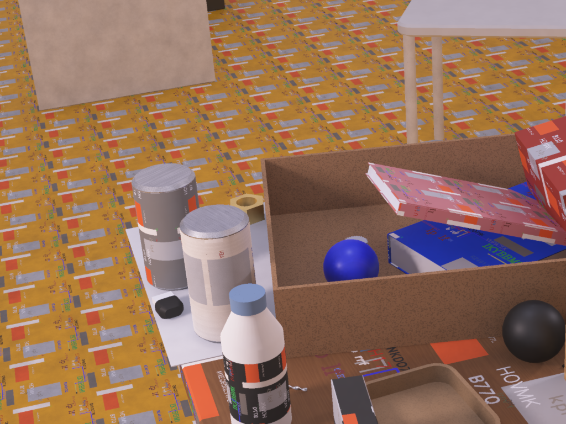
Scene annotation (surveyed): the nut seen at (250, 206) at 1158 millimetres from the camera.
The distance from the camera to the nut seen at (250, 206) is 1158 millimetres.
